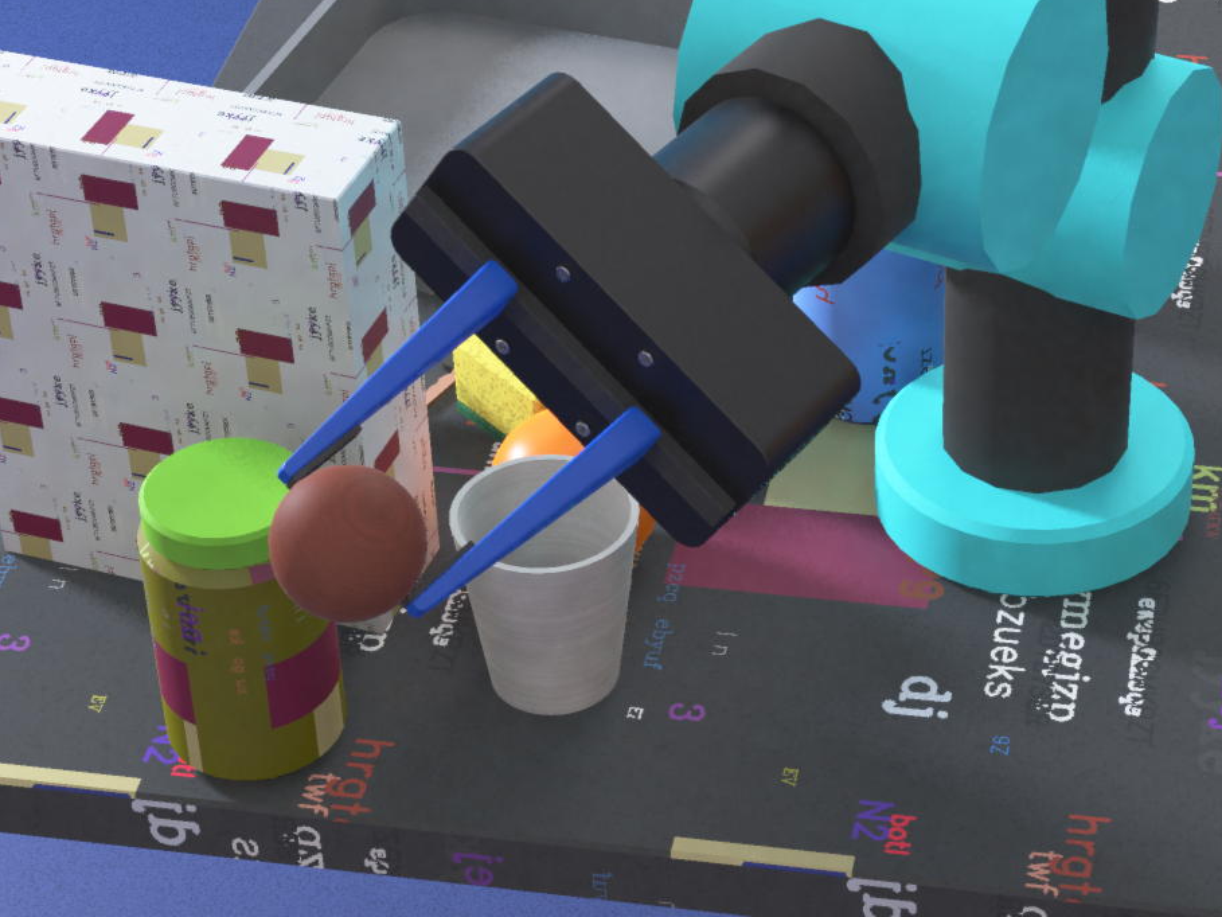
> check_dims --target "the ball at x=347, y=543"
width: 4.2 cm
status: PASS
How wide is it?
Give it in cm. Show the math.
Physical size = 4.2 cm (given)
No estimate is needed, so the answer is 4.2 cm.
